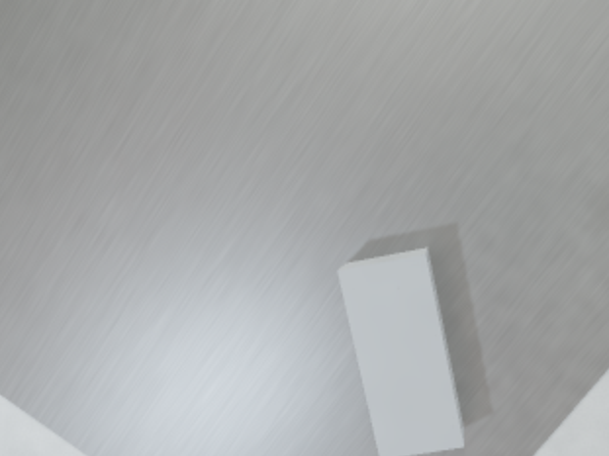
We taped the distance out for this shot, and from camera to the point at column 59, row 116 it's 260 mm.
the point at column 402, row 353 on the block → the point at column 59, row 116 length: 160 mm
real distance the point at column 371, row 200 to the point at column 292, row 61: 58 mm
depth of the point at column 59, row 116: 260 mm
